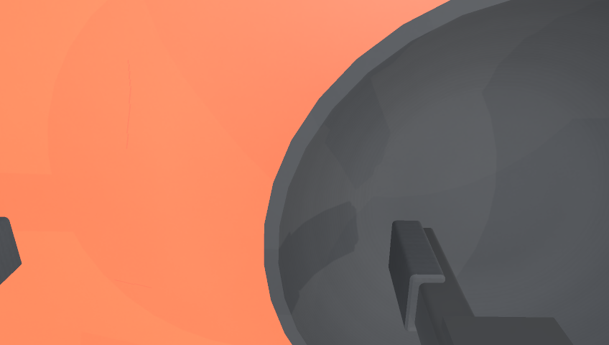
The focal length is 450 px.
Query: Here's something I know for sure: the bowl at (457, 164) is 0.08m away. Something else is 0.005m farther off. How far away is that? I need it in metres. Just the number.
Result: 0.085
